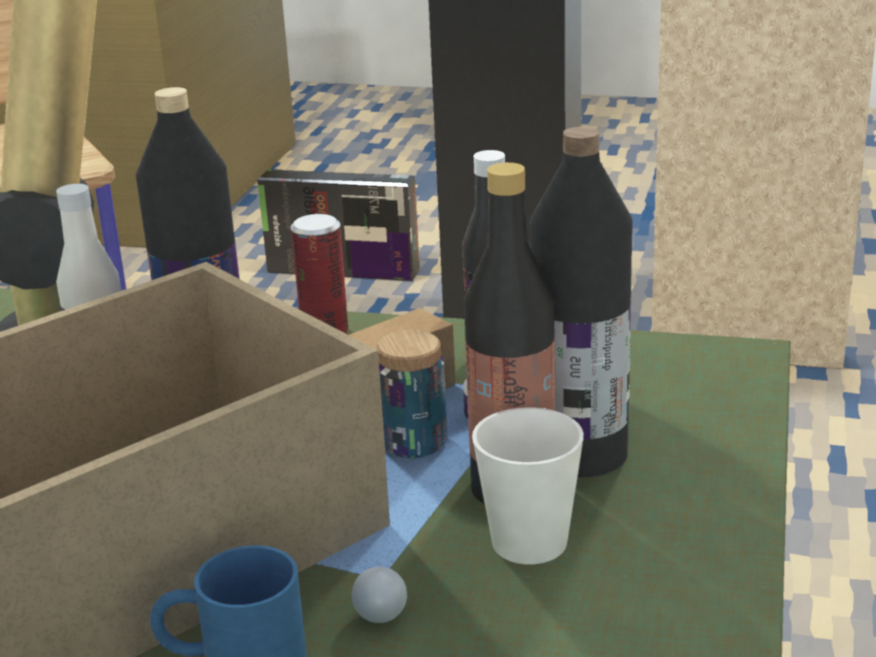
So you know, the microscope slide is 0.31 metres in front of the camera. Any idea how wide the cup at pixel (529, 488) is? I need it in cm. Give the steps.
Depth ≈ 109.6 cm
Edge pixels: (483, 493), (577, 476)
Span in pixels = √((577 - 483)² + (493 - 476)²) = 96 px
Focal length ≈ 1360 px
Physical span = depth × span in pixels / focal length = 109.6 × 96 / 1360 = 7.7 cm
